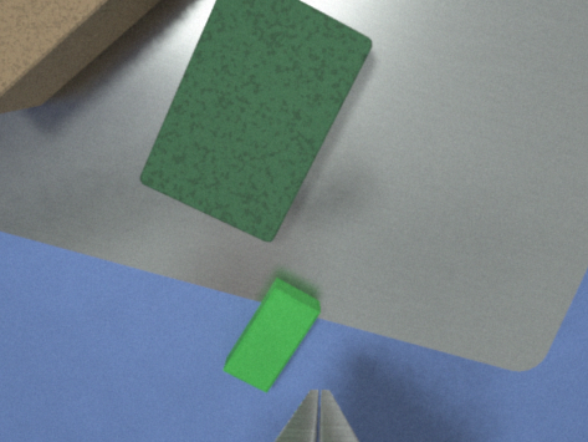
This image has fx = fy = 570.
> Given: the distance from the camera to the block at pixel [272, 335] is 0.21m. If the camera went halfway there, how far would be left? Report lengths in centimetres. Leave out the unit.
10.5
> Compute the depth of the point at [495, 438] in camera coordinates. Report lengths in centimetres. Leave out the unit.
23.4
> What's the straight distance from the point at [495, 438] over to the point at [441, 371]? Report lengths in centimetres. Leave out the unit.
4.1
